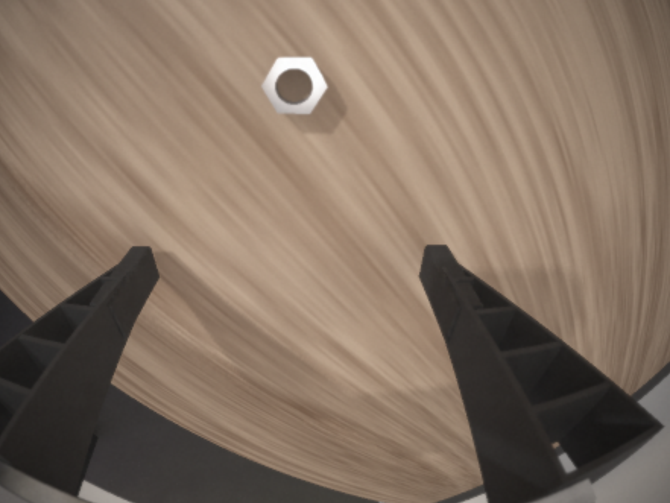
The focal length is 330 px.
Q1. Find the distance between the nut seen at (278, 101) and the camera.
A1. about 8.6 cm

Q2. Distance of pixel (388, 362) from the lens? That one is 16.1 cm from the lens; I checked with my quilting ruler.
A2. 16.1 cm

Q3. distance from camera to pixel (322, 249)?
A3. about 12.2 cm

